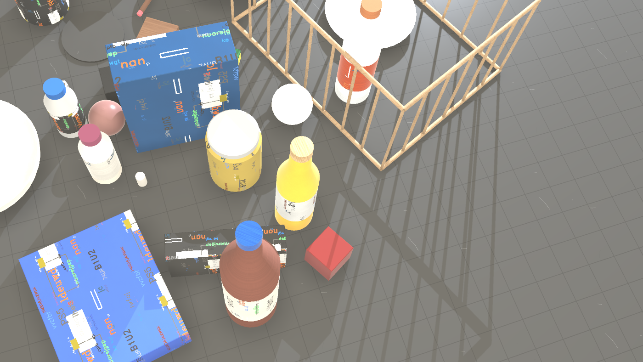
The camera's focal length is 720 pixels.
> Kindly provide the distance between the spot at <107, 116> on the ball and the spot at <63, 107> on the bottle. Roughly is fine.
7 cm
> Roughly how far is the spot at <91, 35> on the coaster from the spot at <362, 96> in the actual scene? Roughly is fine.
47 cm
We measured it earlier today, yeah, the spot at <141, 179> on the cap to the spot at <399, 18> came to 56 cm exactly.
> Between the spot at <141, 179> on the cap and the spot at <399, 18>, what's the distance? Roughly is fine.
56 cm
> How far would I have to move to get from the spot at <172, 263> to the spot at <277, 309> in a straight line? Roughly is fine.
18 cm
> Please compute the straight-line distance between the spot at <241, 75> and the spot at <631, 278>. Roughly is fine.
74 cm
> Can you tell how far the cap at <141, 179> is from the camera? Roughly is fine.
114 cm
